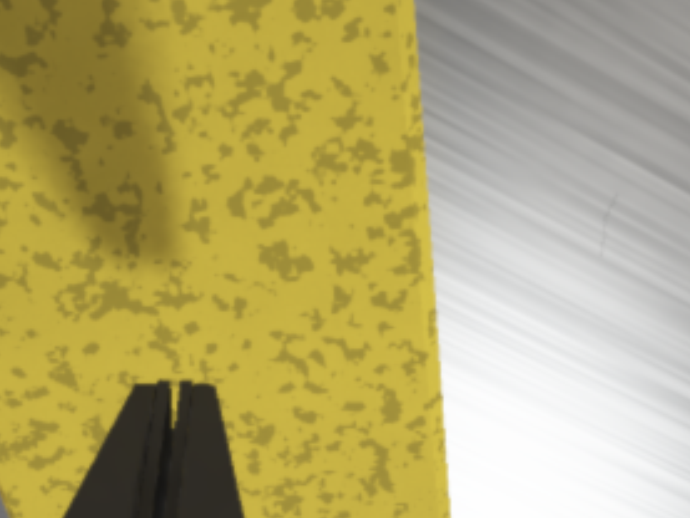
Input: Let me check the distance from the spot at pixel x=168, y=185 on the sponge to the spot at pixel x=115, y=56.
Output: 17 mm.
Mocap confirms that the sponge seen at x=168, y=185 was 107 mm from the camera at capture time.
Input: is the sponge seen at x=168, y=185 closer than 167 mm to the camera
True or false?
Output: True.
